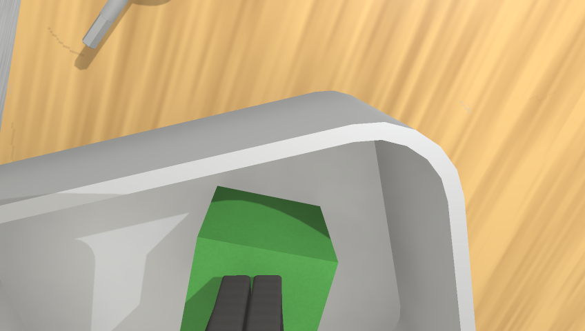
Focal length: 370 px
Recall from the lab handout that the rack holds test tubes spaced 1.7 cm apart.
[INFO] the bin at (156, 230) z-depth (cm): 14
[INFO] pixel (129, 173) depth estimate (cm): 7
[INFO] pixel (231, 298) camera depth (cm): 9
